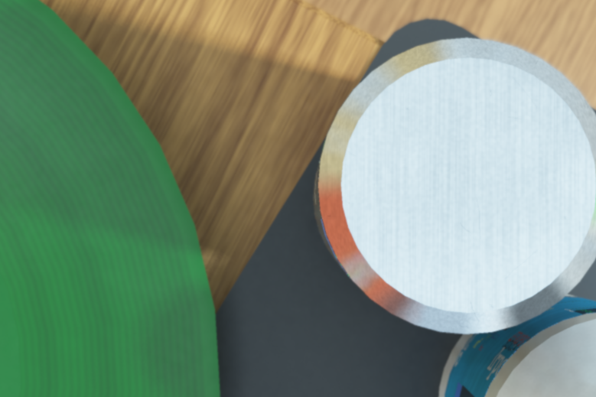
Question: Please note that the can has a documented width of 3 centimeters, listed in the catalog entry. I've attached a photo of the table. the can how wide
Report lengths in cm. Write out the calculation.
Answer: Actual span ~ 3.0 cm (given)
There's nothing to calculate: the width is 3.0 cm.
